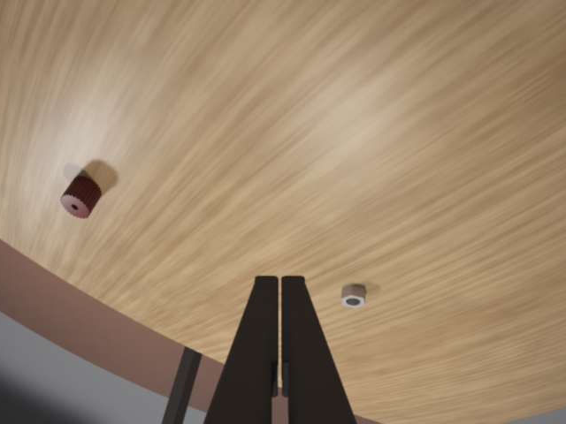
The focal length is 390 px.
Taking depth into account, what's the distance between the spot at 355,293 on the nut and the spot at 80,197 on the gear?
about 23.2 cm
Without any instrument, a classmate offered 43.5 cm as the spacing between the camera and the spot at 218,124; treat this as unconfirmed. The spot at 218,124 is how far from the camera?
about 22.3 cm
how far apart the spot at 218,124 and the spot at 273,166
about 4.3 cm
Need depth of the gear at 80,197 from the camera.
about 26.6 cm
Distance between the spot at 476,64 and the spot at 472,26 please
about 2 cm
